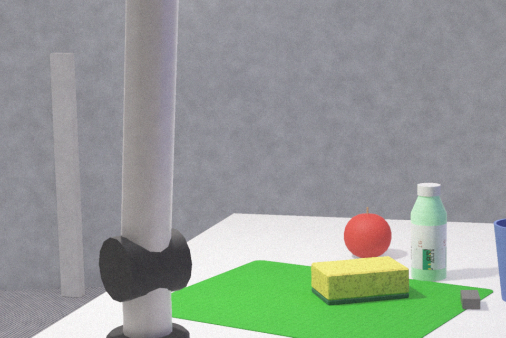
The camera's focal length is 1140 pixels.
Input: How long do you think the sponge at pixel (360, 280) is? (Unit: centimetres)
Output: 12 cm.
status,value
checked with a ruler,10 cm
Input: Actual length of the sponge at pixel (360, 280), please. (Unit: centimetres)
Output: 10 cm.
